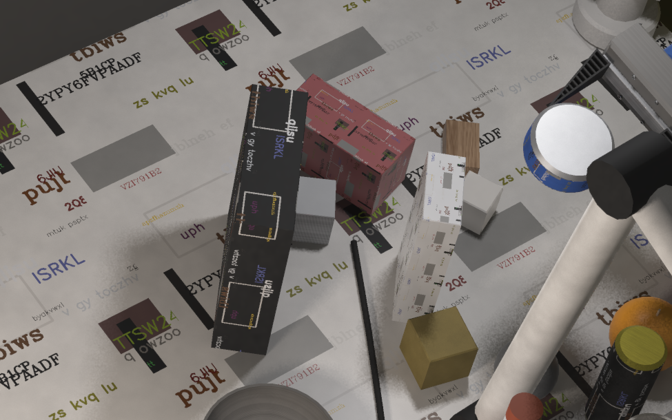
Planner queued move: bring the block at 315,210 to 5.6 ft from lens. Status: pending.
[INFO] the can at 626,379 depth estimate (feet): 7.2
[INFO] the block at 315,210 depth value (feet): 7.7
